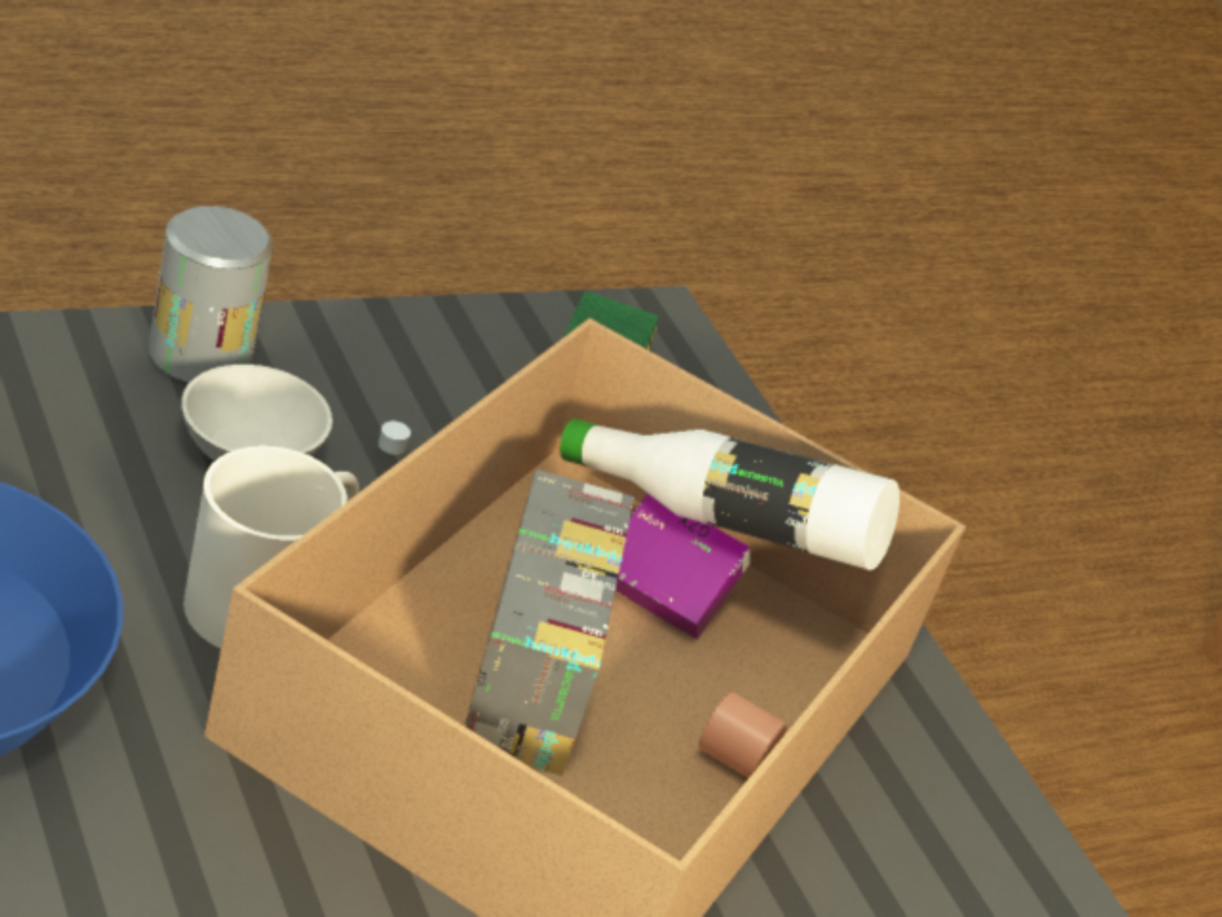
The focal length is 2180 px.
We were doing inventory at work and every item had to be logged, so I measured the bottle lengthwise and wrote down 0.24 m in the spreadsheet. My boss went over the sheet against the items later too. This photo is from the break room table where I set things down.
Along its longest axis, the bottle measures 0.24 m.
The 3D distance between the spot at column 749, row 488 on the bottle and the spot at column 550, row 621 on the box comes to 0.19 m.
